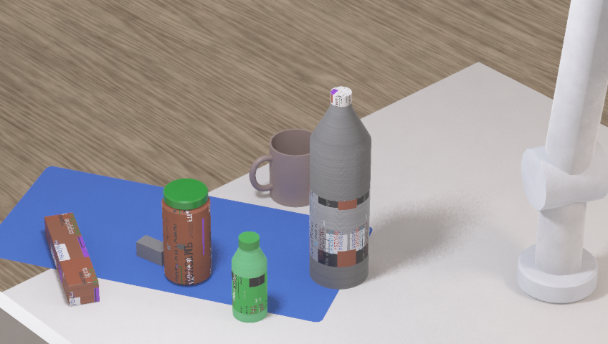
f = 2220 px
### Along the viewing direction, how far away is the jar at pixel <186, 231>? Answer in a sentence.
The distance between the lens and the jar at pixel <186, 231> is 3.21 m.

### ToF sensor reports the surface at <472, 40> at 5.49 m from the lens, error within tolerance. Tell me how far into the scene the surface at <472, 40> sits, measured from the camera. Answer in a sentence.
The distance from the camera to the surface at <472, 40> is 5.49 m.

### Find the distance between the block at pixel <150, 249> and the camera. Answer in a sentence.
The depth of the block at pixel <150, 249> is 3.3 m.

